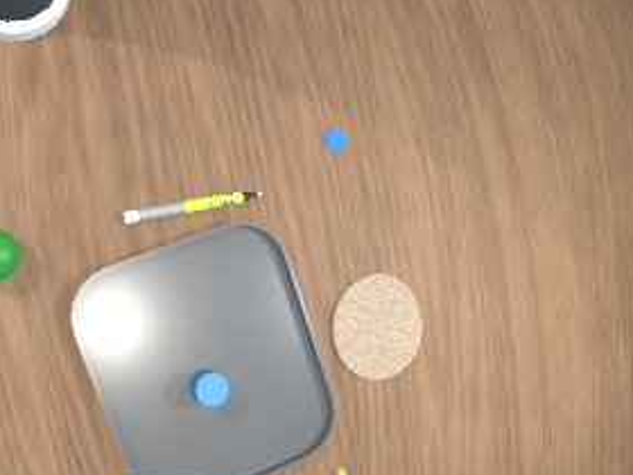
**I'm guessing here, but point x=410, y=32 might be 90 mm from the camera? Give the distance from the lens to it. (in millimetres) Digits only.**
583

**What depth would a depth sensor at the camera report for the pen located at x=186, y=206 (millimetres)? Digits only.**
459

